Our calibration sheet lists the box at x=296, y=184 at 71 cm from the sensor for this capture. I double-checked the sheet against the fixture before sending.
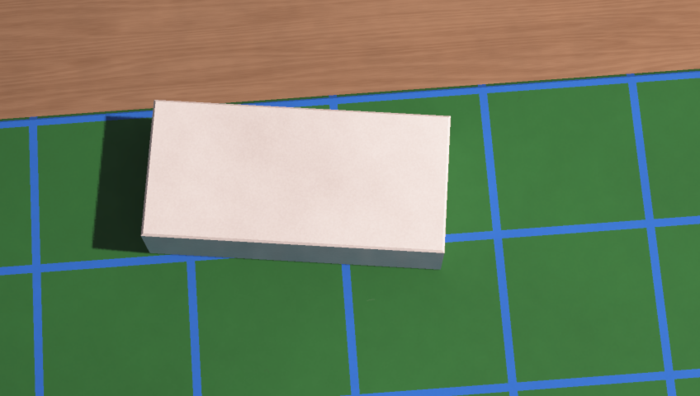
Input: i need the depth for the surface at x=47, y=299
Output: The depth is 73 cm.
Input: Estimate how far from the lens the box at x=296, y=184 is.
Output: That's 71 cm.
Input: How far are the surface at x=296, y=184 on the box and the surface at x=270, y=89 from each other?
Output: I get 114 cm.
